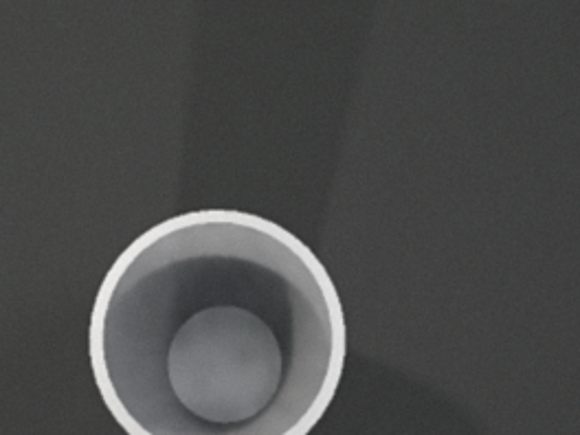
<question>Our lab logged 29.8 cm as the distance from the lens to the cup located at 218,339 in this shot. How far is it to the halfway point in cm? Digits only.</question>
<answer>14.9</answer>
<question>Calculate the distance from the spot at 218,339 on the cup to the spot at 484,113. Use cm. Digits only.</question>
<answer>13.8</answer>
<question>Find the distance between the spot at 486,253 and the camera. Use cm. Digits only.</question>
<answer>31.6</answer>
